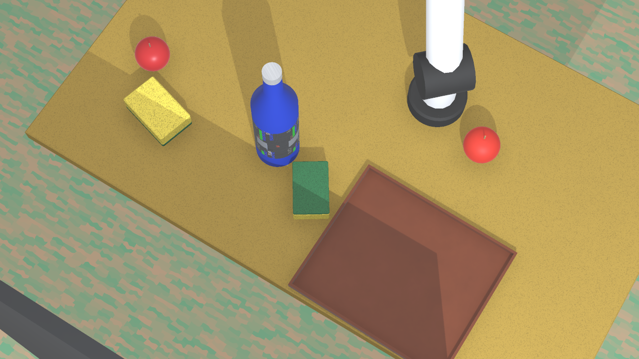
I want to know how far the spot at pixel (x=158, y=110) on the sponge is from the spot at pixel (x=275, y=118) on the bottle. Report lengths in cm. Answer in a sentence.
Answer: It's about 28 centimeters.
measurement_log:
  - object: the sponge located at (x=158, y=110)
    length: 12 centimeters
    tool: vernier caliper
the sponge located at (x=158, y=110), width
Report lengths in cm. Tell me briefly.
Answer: 8 centimeters
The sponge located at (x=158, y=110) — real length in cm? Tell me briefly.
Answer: 12 centimeters.
